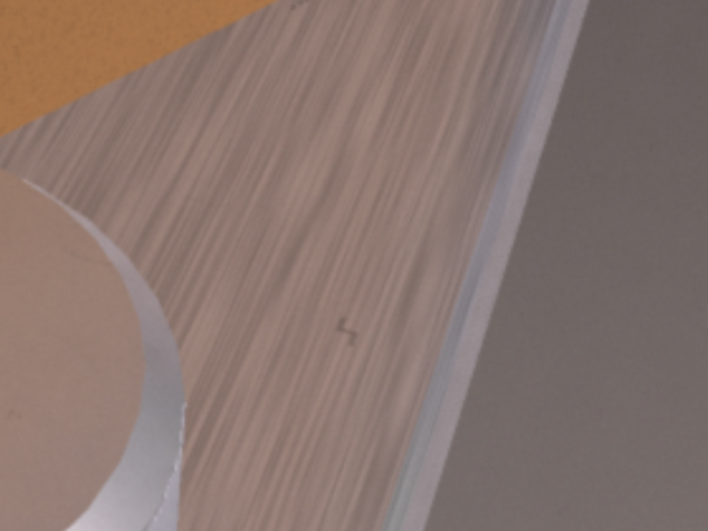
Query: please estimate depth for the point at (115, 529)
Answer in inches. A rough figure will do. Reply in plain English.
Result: The point at (115, 529) sits 8 inches from the camera.
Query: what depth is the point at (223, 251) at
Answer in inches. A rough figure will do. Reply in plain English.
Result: The distance between the lens and the point at (223, 251) is 11 inches.
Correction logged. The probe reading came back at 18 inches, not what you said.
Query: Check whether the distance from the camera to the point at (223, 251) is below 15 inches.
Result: No.
